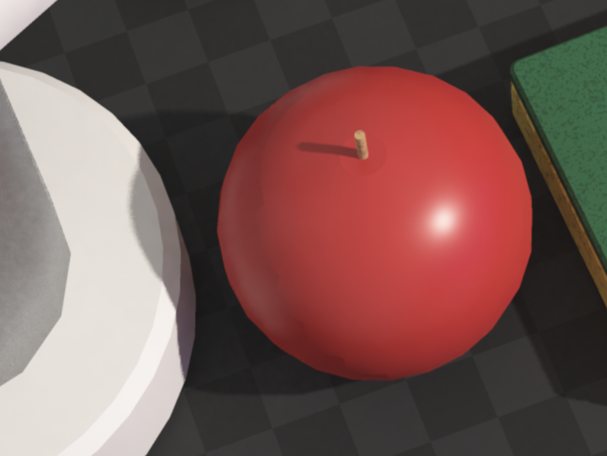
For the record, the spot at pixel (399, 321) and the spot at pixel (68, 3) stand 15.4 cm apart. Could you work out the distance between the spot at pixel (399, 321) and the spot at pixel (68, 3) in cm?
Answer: 15.4
